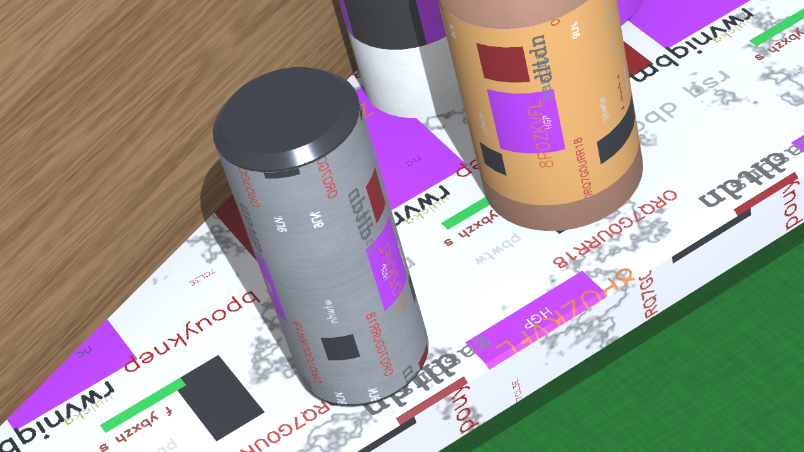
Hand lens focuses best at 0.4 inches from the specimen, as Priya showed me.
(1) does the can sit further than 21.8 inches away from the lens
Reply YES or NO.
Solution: YES
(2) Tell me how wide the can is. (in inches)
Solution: Around 2.1 inches
